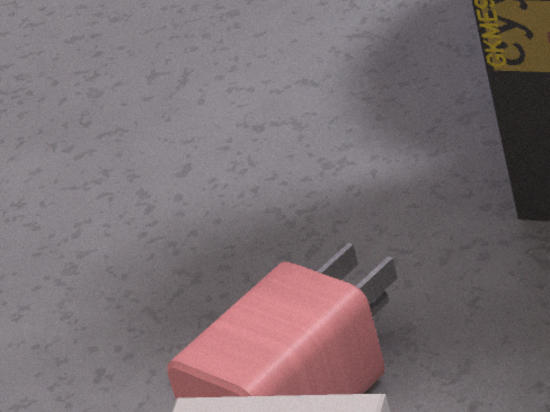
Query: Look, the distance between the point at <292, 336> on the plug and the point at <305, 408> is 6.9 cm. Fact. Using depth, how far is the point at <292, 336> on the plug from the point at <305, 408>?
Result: 6.9 cm
